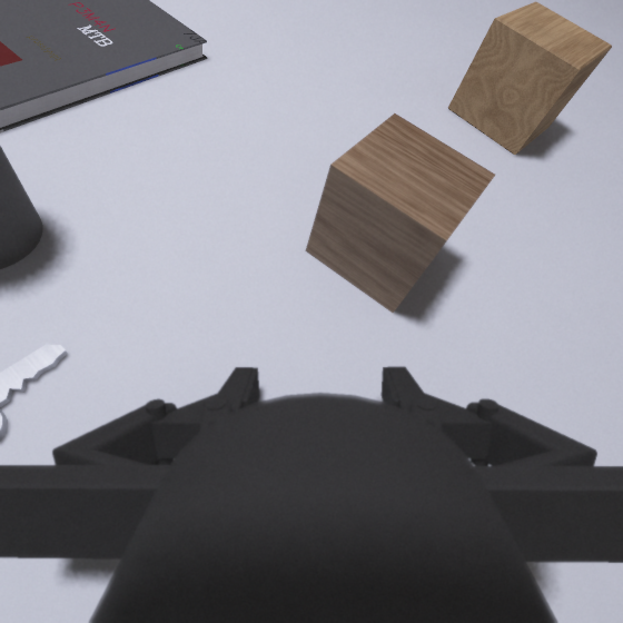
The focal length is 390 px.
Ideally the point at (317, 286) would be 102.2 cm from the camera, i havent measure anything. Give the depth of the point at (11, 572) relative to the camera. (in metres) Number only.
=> 0.097
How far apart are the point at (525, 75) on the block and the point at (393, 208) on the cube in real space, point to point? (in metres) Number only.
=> 0.155
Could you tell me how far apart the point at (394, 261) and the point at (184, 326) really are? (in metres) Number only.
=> 0.078
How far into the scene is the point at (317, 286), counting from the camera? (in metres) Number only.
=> 0.159
